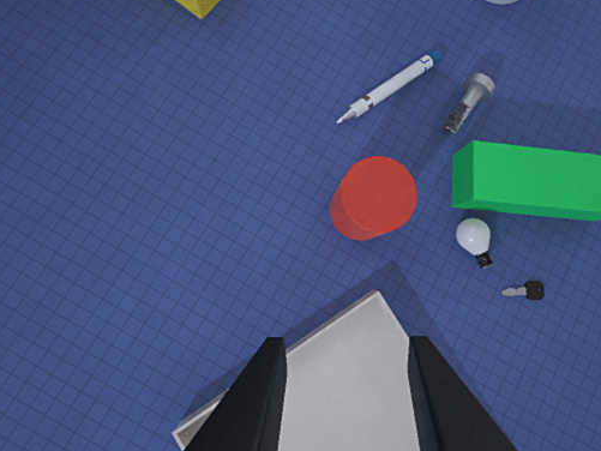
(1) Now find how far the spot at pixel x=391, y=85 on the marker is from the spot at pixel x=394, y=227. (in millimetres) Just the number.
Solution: 166
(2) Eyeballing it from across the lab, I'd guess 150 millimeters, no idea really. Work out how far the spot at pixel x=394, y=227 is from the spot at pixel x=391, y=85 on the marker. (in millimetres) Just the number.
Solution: 166
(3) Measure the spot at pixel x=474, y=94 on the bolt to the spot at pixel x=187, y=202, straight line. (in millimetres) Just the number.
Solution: 293
